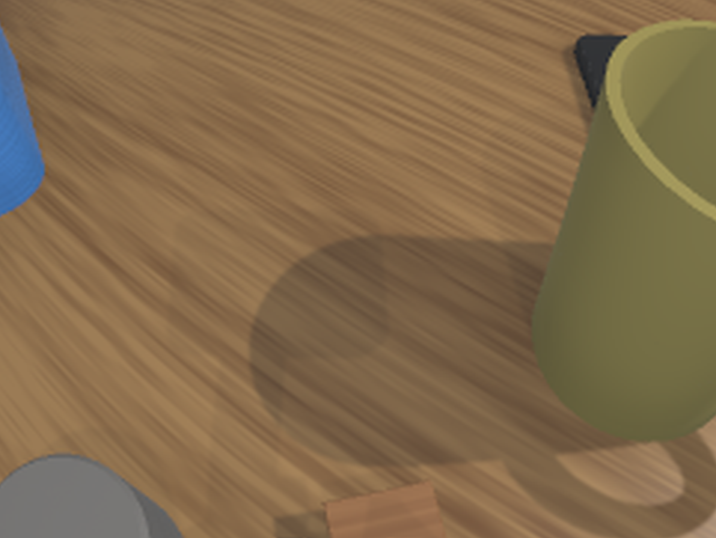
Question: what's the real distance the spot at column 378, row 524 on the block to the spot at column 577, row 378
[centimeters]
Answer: about 6 cm

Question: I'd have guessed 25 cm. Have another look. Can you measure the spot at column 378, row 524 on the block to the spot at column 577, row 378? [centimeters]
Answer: about 6 cm

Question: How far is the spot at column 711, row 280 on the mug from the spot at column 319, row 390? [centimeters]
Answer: about 11 cm

